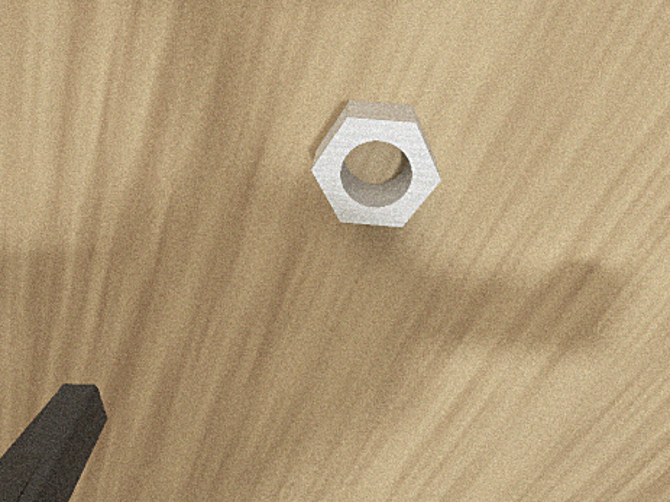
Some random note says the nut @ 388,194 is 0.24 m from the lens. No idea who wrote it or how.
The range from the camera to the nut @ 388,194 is 0.13 m.
